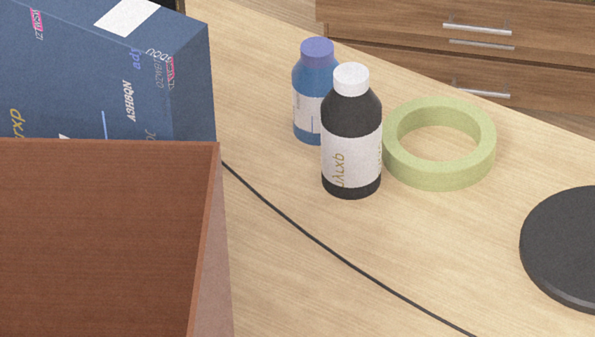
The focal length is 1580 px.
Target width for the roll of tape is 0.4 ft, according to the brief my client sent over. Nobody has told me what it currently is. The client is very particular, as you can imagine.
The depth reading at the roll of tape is 4.5 ft.
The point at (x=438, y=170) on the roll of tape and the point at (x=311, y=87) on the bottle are 0.4 ft apart.
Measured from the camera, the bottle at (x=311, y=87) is 4.6 ft away.
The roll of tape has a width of 0.3 ft.
